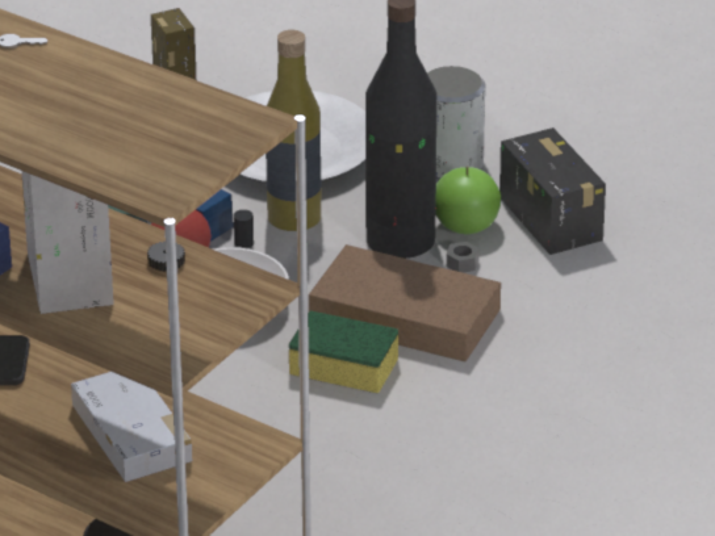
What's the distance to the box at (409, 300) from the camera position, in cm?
330 cm
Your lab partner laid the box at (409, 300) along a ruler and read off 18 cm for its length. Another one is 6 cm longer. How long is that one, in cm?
24 cm
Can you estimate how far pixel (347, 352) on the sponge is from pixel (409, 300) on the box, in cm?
11 cm
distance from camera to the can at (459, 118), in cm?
341 cm
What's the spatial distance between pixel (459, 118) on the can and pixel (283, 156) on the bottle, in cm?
21 cm
